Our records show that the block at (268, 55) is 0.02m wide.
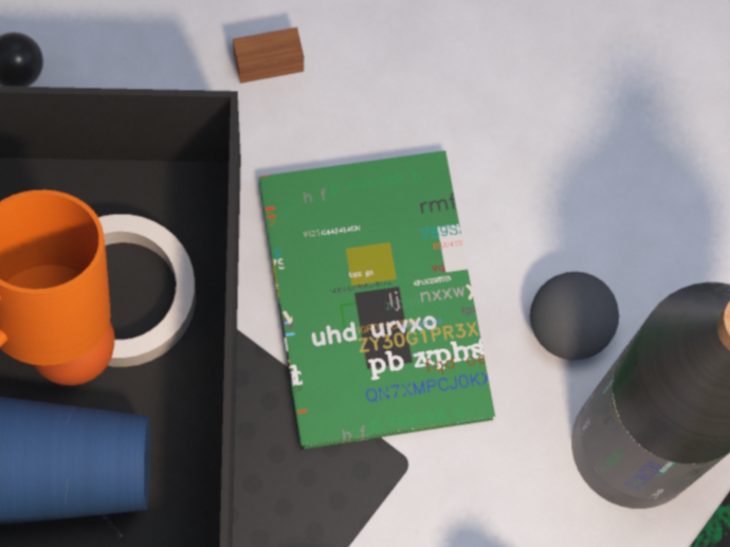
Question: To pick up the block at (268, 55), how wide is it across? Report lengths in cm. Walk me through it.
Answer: Actual span ≈ 2.0 cm (given)
There's nothing to calculate: the width is 2.0 cm.
